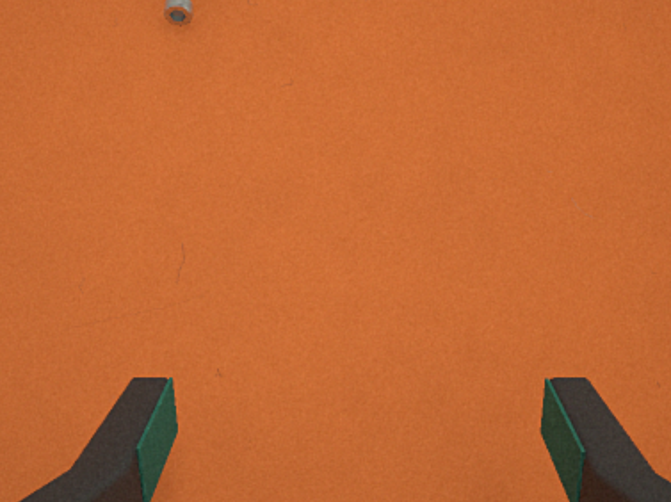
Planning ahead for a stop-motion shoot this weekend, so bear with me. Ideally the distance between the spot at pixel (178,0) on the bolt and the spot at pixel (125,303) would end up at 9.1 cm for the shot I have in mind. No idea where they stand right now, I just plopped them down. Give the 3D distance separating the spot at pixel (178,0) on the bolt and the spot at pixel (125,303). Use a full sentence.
Going straight from the spot at pixel (178,0) on the bolt to the spot at pixel (125,303) covers 10.2 cm.
